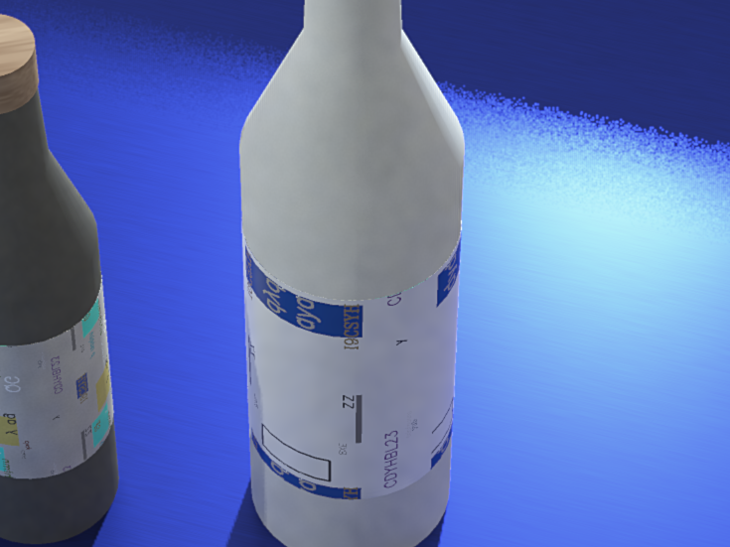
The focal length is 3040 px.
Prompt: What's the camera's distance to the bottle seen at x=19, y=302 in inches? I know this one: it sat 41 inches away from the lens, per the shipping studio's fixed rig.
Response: 41

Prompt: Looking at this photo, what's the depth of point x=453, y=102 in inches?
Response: 51

